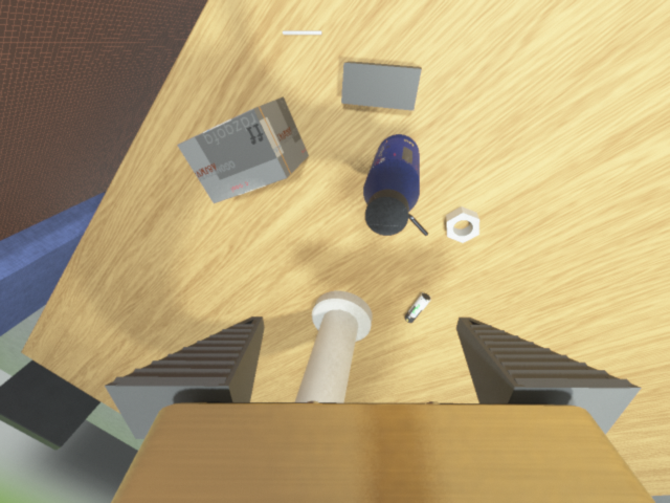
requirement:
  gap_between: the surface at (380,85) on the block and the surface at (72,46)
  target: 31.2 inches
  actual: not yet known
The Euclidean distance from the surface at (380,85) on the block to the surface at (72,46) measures 26.5 inches.
